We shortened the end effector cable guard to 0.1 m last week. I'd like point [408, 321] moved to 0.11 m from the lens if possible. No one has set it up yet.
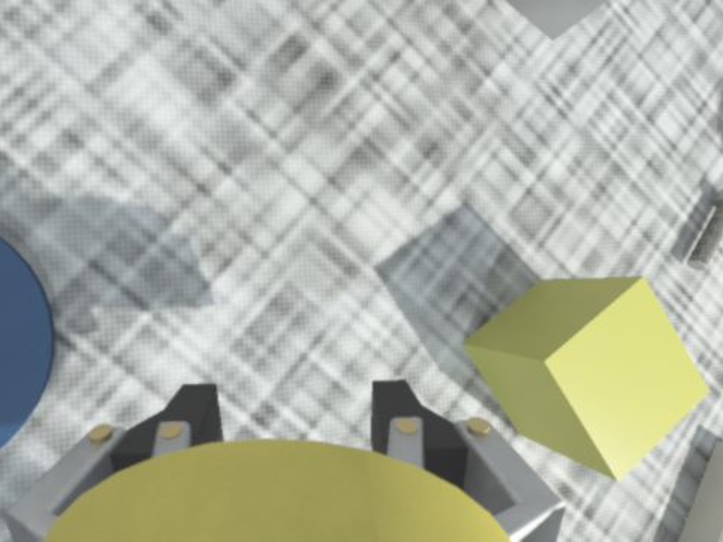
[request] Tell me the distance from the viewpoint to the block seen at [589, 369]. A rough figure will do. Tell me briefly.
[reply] Measured from the camera, the block seen at [589, 369] is 0.15 m away.
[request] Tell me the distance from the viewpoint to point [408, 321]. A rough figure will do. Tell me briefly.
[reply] Point [408, 321] has a depth from the camera of 0.19 m.
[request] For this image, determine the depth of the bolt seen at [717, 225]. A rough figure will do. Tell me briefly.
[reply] The distance between the lens and the bolt seen at [717, 225] is 0.23 m.
